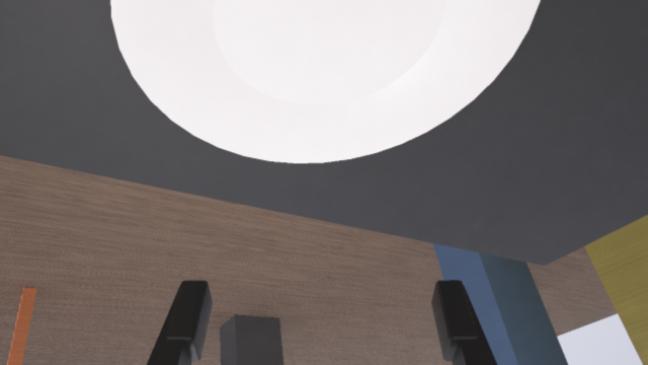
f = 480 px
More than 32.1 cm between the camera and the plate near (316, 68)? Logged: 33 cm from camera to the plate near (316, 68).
yes
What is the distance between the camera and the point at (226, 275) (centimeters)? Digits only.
251.6
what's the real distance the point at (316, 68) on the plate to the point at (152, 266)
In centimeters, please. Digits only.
219.7
